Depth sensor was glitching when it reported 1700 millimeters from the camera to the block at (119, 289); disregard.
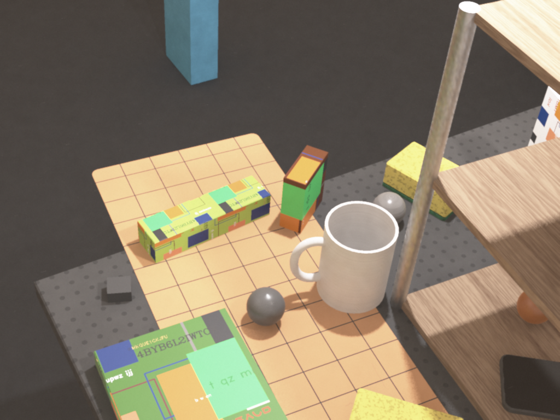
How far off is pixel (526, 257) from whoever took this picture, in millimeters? ~740 millimeters
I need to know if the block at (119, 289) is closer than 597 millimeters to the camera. no
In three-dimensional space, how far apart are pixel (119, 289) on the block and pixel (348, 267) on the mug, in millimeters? ~255 millimeters
